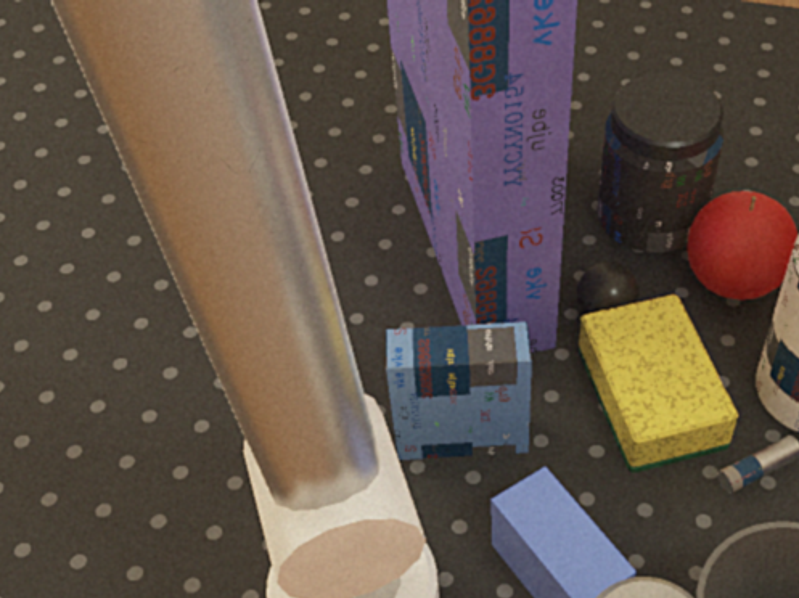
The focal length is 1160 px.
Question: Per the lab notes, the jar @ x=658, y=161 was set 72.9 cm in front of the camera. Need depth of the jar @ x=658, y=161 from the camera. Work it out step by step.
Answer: Depth ≈ 72.9 cm (from the question)
Answer: 72.9 cm
